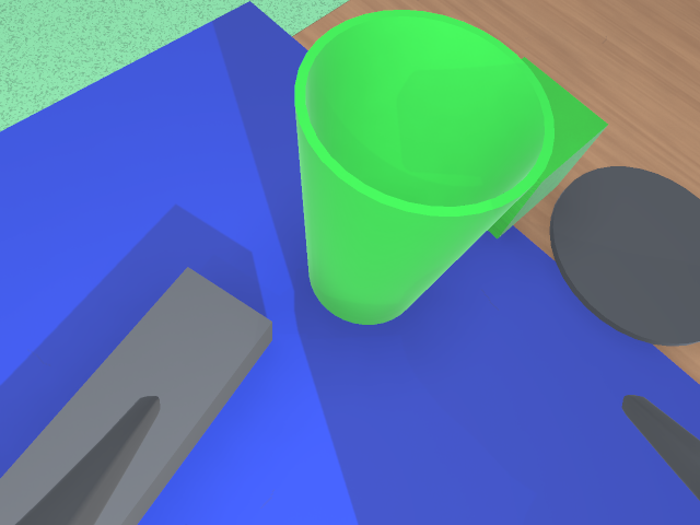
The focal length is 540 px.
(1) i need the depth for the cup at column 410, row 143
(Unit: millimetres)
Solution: 215 millimeters
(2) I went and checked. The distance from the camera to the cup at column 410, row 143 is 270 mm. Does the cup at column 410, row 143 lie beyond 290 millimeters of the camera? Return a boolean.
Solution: false
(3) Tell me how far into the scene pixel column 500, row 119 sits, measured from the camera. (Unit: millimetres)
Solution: 226 millimeters
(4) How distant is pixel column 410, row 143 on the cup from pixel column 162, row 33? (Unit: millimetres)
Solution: 1572 millimeters
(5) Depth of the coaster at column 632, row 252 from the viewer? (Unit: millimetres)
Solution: 348 millimeters
